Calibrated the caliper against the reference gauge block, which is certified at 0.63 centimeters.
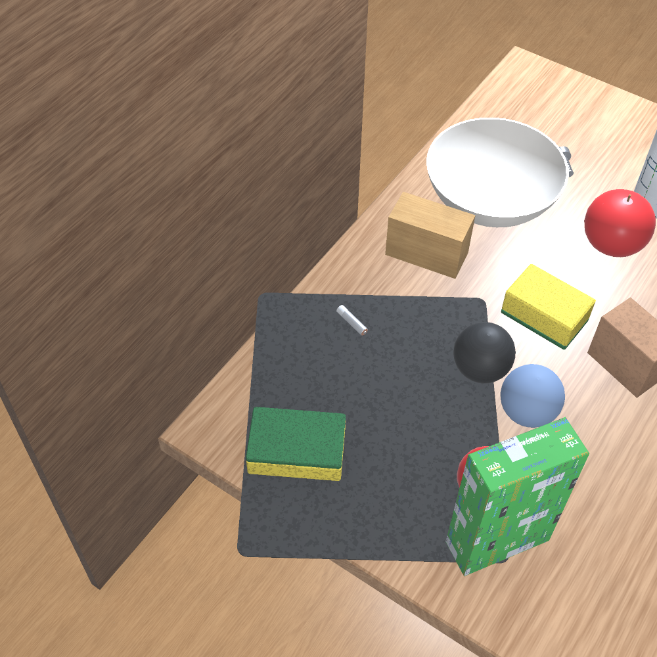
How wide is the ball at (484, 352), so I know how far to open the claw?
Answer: 7 centimeters
